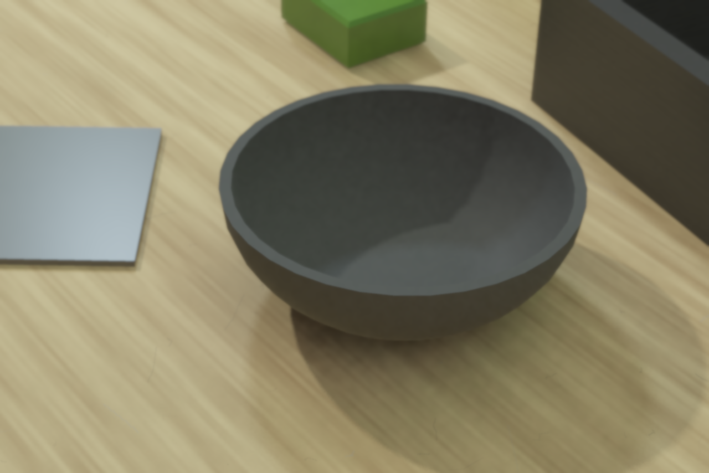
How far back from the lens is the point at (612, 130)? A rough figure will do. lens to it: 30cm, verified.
30cm
